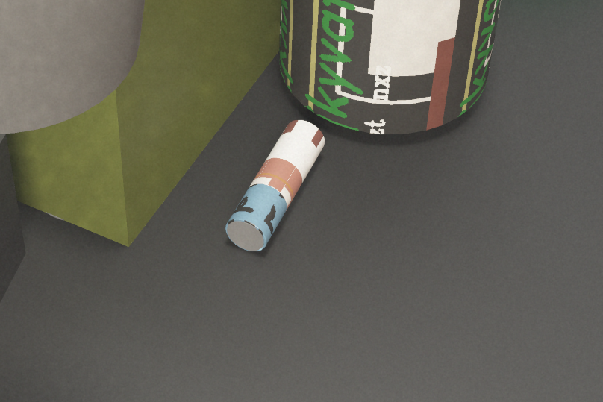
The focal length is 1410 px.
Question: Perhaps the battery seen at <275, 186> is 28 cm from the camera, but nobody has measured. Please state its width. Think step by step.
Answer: Depth ~ 45.9 cm
Edge pixels: (257, 174), (293, 196)
Apparent span = sqrt((293 - 257)**2 + (196 - 174)**2) = 42 px
Actual span = depth * apparent span / focal length = 45.9 * 42 / 1410 = 1.4 cm
